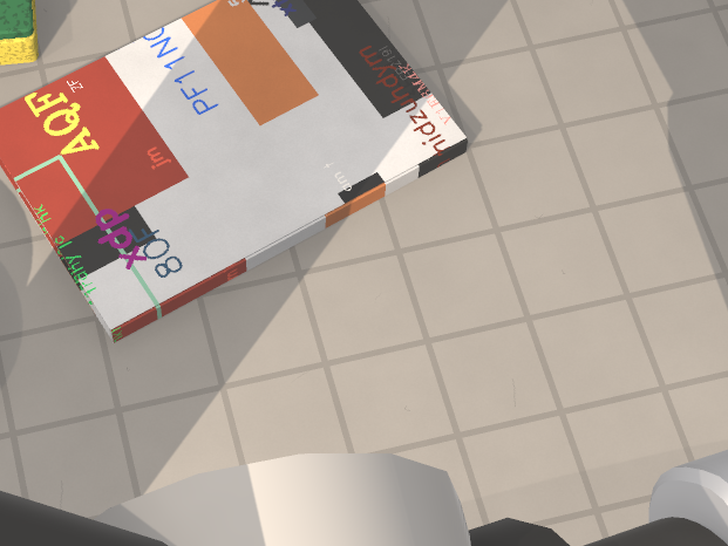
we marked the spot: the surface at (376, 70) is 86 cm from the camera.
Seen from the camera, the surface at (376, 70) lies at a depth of 86 cm.
